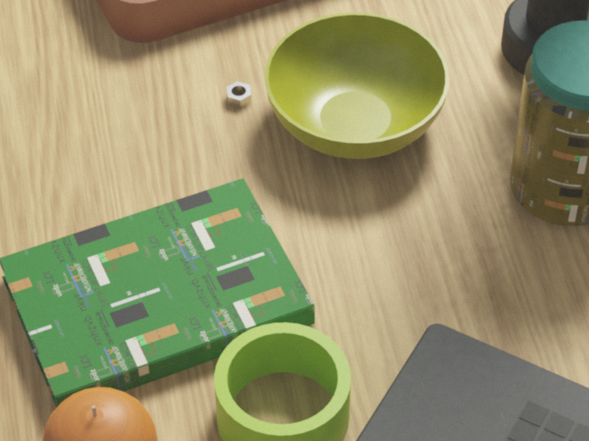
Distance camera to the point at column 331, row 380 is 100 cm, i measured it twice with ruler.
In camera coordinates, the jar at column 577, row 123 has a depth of 101.9 cm.
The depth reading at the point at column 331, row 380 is 100 cm.
